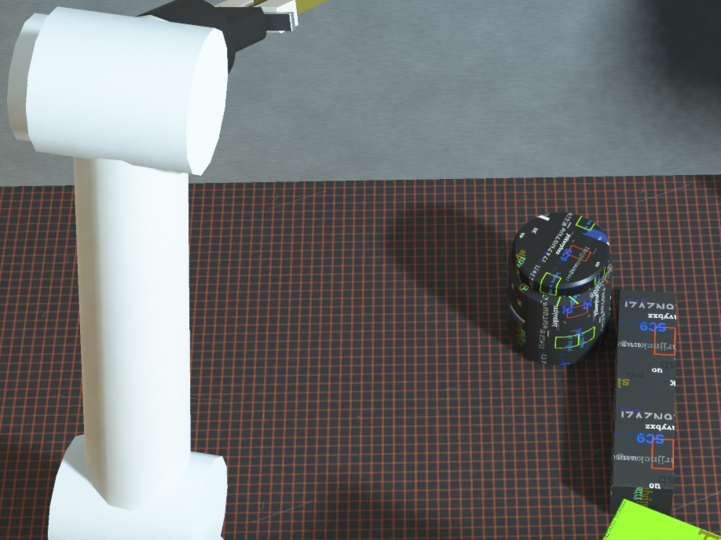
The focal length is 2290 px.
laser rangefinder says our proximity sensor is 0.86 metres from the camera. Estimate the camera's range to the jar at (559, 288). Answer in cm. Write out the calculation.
Real size ≈ 7.7 cm
Endpoints: (507, 288), (611, 288)
Apparent size = 611 − 507 = 104 px
Depth = focal length × real size / apparent size = 2290 × 7.7 / 104 = 169.5 cm
